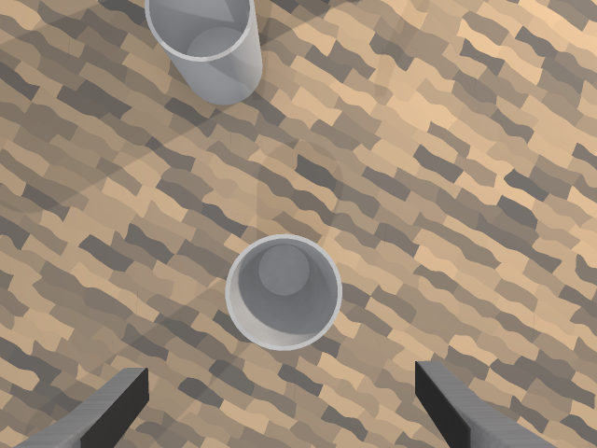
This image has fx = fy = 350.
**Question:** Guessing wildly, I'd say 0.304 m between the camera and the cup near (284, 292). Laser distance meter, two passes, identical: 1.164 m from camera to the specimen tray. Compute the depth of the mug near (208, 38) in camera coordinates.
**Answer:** About 0.329 m

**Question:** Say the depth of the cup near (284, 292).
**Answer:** About 0.335 m

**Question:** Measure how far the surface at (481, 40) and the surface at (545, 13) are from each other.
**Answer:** About 0.069 m

